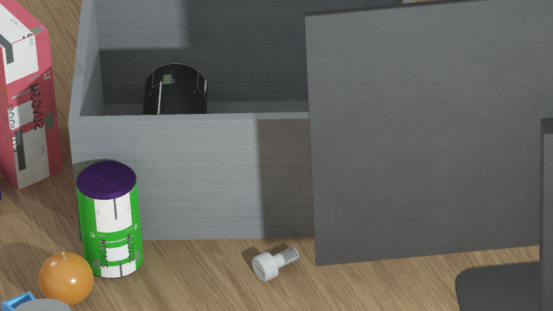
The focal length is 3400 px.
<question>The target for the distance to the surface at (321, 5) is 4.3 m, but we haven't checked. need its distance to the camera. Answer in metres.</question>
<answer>3.93</answer>
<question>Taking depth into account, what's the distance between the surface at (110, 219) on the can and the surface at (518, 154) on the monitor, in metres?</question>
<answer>0.47</answer>
